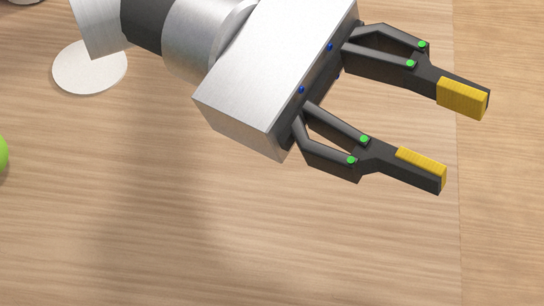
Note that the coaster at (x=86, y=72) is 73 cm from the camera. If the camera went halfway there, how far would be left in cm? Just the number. 36.5
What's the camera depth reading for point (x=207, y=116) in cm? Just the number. 39.1
